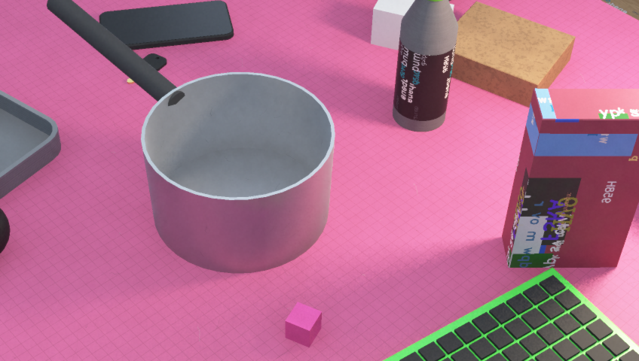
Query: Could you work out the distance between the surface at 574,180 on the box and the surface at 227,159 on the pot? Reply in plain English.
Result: As the crow flies, the surface at 574,180 on the box to the surface at 227,159 on the pot is 34.4cm.
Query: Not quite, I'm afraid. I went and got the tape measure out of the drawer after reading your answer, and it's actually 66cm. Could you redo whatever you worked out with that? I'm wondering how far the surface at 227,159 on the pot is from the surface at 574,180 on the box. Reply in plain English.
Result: The vector from the surface at 574,180 on the box to the surface at 227,159 on the pot has a length of 66cm.
